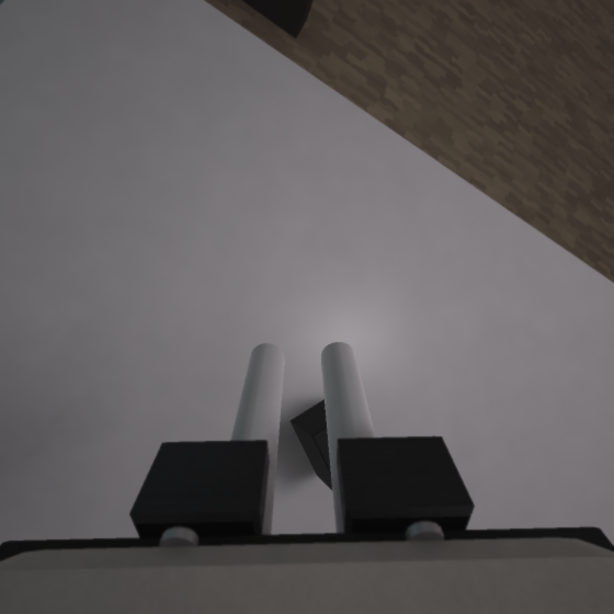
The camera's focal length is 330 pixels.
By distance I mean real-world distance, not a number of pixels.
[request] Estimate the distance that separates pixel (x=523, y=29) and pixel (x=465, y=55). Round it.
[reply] About 48 centimeters apart.
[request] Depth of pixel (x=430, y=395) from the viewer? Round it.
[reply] Close to 32 centimeters.
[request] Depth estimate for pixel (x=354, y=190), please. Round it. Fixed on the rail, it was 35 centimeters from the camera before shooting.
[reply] It's 35 centimeters away.
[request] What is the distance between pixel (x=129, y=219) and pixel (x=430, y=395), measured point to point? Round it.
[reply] Straight line: 33 centimeters.
